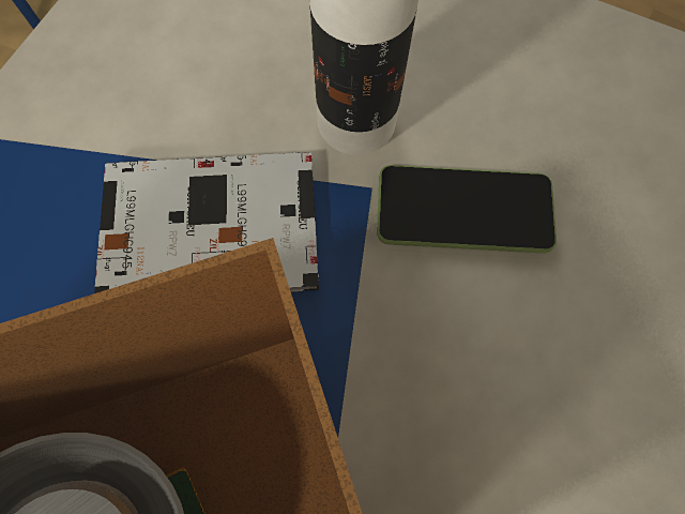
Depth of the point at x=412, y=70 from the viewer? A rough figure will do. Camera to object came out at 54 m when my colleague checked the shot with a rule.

I think there's been a mix-up: it looks like 54 centimeters, not 54 m.

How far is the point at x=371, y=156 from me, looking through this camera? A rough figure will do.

about 51 centimeters

